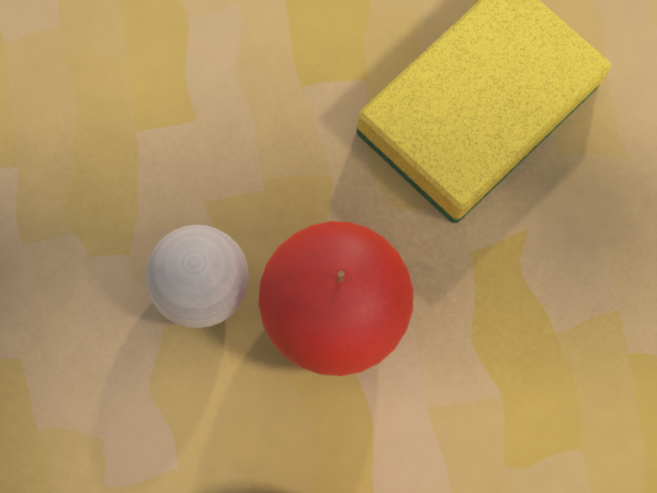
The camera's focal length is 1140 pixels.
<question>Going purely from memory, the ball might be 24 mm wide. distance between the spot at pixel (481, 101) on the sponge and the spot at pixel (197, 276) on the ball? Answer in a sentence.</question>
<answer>It comes to 164 mm.</answer>
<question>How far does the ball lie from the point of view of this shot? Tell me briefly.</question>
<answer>Approximately 503 mm.</answer>
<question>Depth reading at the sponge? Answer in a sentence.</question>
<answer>The depth is 545 mm.</answer>
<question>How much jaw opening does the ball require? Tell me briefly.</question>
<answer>Approximately 46 mm.</answer>
